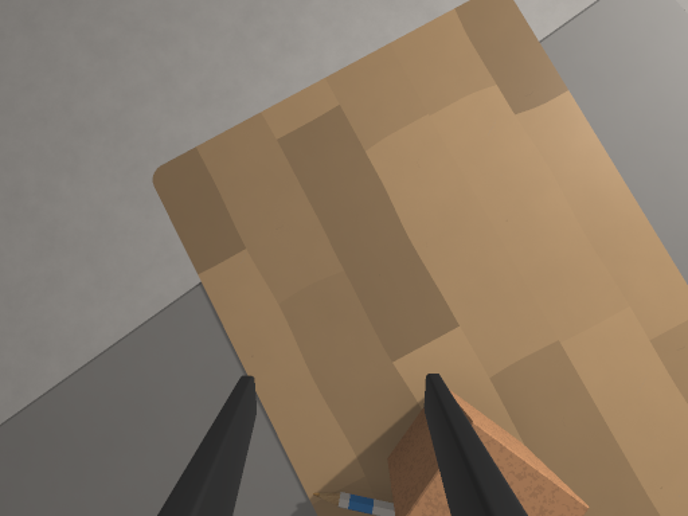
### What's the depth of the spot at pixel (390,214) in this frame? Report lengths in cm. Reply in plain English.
Seen from the camera, the spot at pixel (390,214) lies at a depth of 32cm.

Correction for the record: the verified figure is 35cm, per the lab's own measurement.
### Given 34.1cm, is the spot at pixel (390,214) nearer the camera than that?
No

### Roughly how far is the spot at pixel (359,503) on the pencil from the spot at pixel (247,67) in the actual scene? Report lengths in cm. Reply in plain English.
Measured point to point, the spot at pixel (359,503) on the pencil and the spot at pixel (247,67) are 111.4cm apart.

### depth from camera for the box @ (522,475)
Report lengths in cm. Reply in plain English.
Along the camera's viewing axis, the box @ (522,475) is 23.3cm out.

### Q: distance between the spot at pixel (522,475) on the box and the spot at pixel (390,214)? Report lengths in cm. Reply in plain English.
Measured in 3D, the distance from the spot at pixel (522,475) on the box to the spot at pixel (390,214) is 19.7cm.

